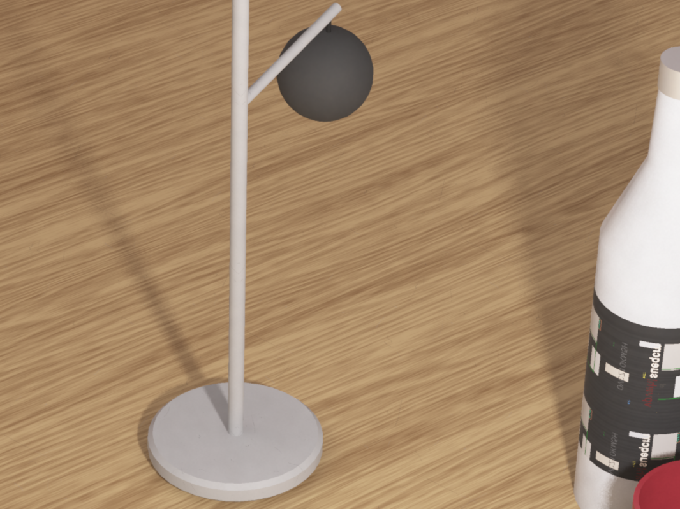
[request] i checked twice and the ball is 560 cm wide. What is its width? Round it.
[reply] That 560 cm doesn't fit this picture. I'd estimate 6 cm.
